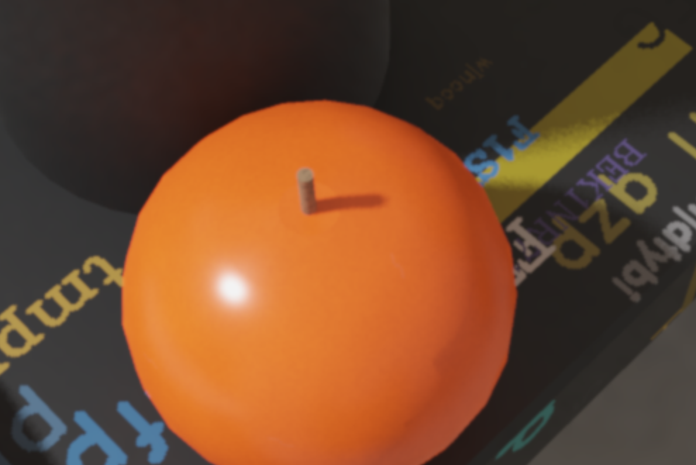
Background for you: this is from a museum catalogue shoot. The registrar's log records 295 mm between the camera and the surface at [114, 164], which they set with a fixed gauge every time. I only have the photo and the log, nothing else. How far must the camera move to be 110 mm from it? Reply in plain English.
Going by the figure you gave, it's 185 mm.
